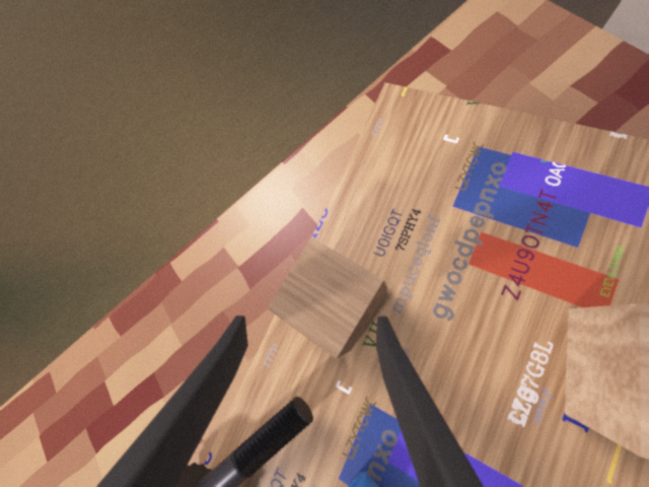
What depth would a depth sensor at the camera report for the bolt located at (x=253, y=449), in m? 0.159 m from the camera.
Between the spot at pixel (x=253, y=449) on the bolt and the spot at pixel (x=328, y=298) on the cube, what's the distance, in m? roughly 0.089 m
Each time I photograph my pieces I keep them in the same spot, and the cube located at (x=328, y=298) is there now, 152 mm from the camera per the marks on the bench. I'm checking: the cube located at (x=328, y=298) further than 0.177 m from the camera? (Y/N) N.
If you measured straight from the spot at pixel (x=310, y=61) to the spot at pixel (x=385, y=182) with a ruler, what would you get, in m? Straight line: 1.103 m.
